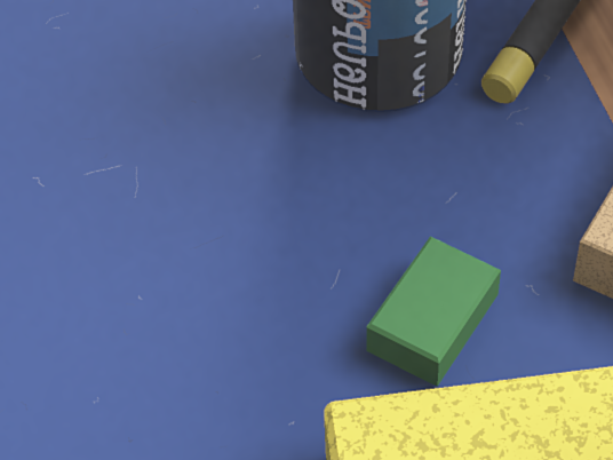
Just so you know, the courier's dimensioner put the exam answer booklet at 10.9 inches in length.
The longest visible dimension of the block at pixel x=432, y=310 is 1.5 inches.
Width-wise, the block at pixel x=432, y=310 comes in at 1 inch.
